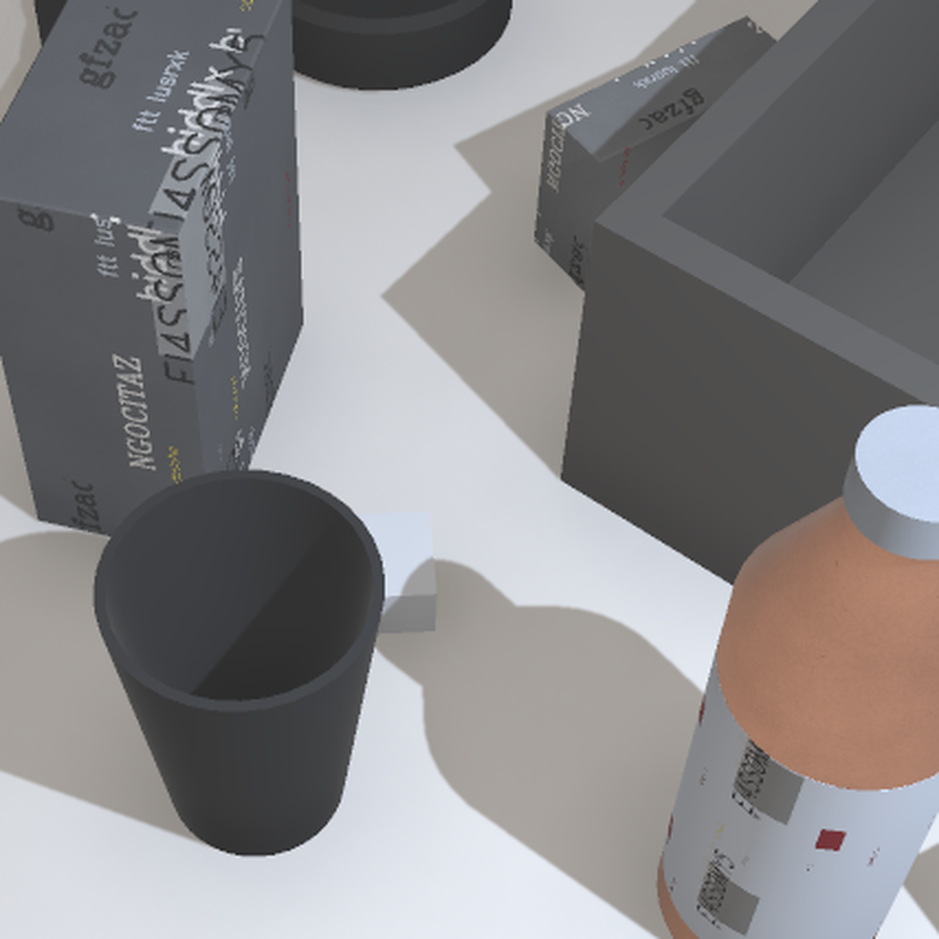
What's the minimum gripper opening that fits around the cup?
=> About 7 centimeters.
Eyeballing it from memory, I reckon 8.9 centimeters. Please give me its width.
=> About 7 centimeters.
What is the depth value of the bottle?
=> About 43.2 centimeters.
